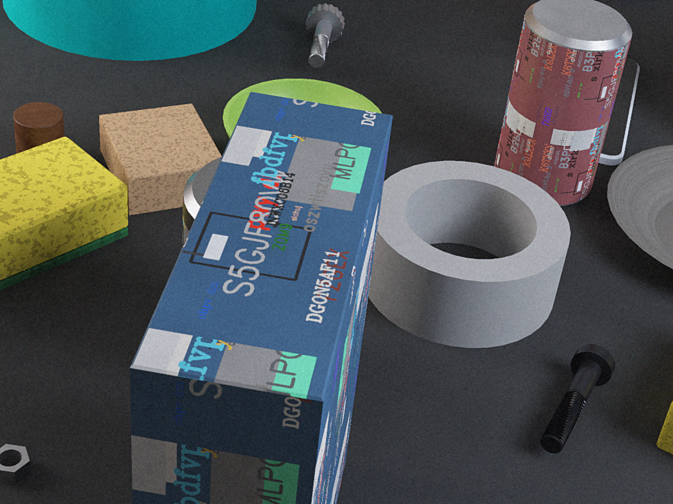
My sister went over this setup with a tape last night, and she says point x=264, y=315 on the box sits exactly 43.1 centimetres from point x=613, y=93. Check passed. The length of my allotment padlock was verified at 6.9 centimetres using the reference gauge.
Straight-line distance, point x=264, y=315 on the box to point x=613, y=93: 43.1 centimetres.
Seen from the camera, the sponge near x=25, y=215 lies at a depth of 67.3 centimetres.
